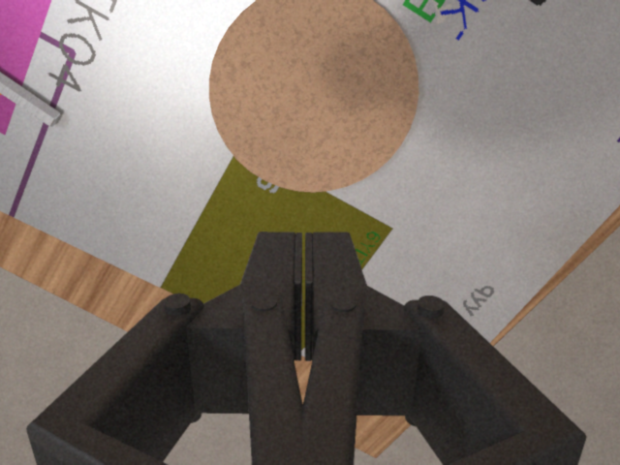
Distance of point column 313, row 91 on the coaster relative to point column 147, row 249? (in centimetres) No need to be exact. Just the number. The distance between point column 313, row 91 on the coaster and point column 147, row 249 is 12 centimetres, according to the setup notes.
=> 12
